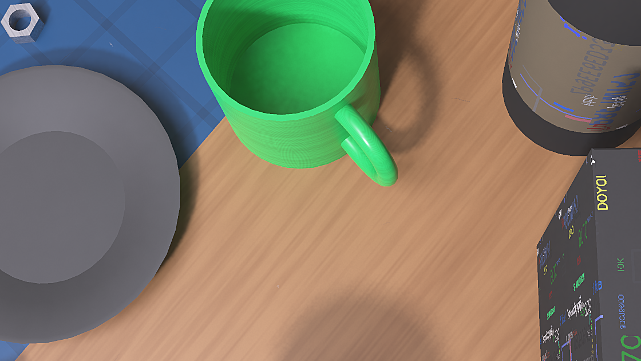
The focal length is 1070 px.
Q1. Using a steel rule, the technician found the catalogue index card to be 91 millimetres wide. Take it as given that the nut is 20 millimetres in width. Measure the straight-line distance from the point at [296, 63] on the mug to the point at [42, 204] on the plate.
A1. 155 millimetres

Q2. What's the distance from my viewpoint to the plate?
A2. 573 millimetres

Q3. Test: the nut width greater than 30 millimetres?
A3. Nope

